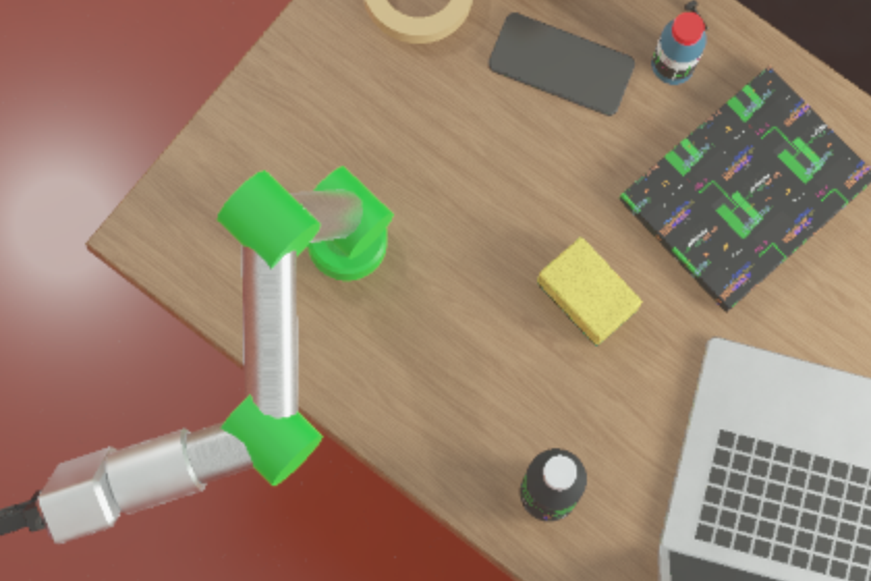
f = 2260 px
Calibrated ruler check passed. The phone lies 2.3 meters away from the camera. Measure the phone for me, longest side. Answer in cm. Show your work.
Distance from the camera = 230.0 cm (given)
Endpoints: (498, 39), (624, 88)
Size in pixels = √((624 − 498)² + (88 − 39)²) = 135 px
True size = distance from the camera × size in pixels / focal length = 230.0 × 135 / 2260 = 13.7 cm
